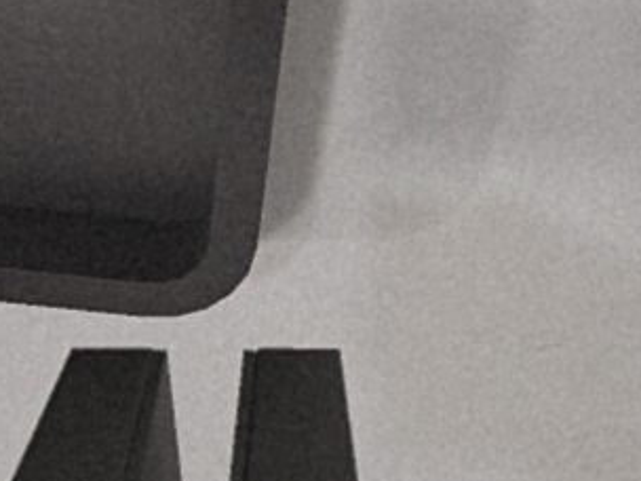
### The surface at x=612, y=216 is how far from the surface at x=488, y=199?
22 mm

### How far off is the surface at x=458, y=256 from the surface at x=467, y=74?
36 mm

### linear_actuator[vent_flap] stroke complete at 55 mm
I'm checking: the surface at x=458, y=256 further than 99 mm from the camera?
yep

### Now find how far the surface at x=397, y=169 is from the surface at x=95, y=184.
50 mm

